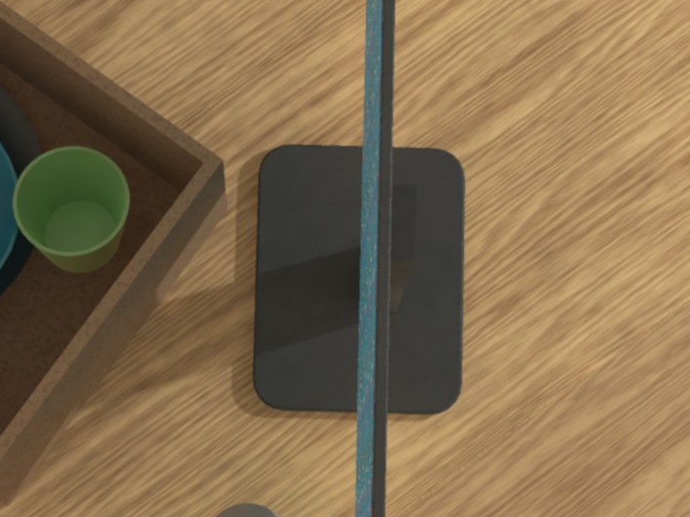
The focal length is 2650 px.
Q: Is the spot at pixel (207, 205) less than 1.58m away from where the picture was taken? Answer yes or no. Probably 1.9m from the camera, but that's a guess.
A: No.
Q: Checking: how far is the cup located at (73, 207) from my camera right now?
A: About 2.13m.
